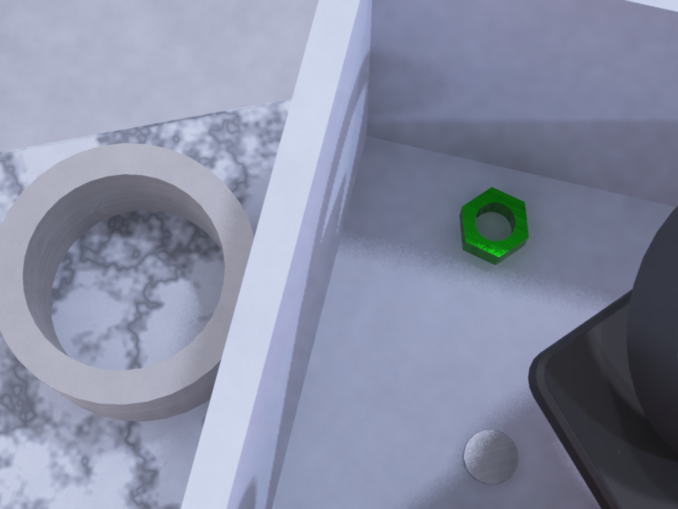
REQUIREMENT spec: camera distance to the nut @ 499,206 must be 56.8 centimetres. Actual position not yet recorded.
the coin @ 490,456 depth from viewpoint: 51.6 centimetres
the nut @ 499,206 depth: 53.5 centimetres
